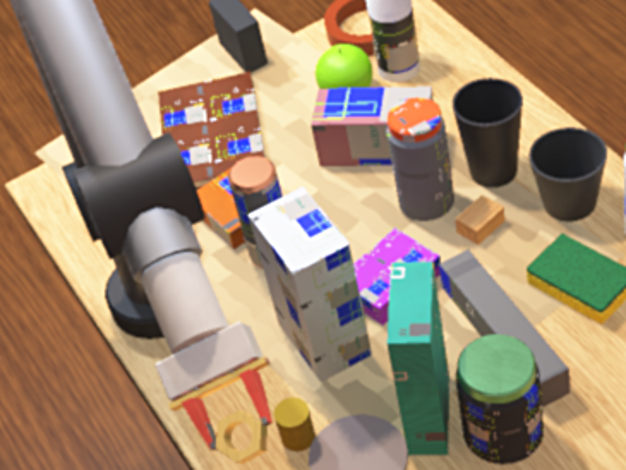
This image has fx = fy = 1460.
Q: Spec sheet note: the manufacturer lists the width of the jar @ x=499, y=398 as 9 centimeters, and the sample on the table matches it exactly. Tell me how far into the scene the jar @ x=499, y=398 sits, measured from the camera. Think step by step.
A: Actual span ≈ 9.0 cm, as given
Edge pixels: (459, 402), (541, 396)
Apparent span = √((541 - 459)² + (402 - 396)²) = 82 px
Distance from the camera = focal length · actual span / apparent span = 1460 · 9.0 / 82 = 160.2 cm
